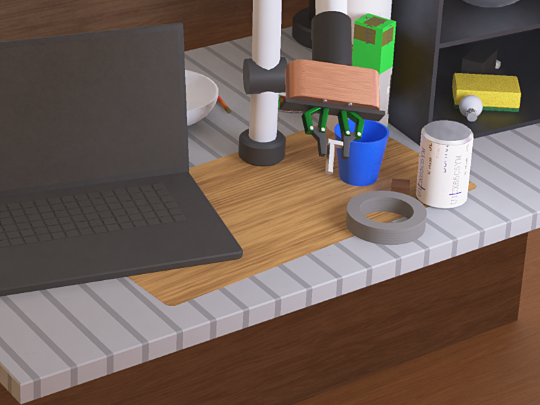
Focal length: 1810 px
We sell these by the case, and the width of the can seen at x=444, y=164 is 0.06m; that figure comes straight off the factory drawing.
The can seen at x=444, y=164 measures 0.06m across.
